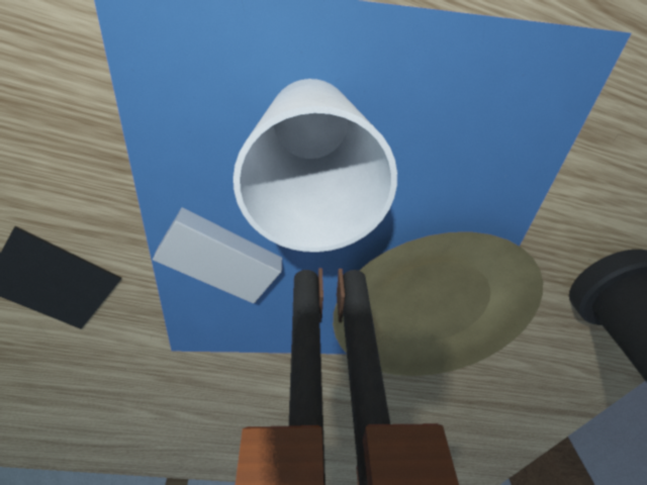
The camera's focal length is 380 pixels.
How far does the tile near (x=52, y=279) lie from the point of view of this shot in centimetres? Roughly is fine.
about 35 cm
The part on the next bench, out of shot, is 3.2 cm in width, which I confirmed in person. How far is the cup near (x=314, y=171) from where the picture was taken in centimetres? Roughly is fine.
about 27 cm
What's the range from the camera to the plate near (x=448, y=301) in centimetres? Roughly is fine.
about 39 cm
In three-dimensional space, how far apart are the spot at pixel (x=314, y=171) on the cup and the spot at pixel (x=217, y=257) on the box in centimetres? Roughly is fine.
about 11 cm
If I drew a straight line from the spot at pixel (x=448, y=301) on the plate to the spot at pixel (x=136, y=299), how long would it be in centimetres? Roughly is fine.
about 31 cm
